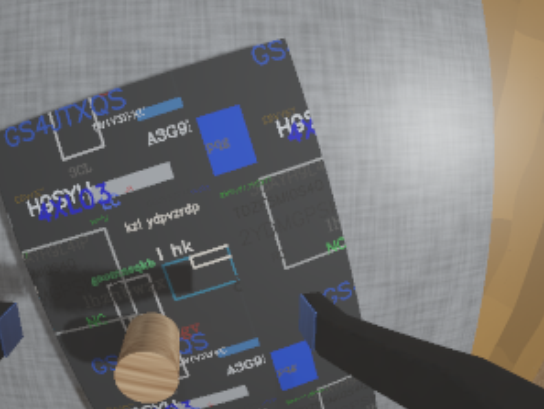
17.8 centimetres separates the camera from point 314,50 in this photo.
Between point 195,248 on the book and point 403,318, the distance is 12.6 centimetres.
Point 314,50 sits 17.8 centimetres from the camera.
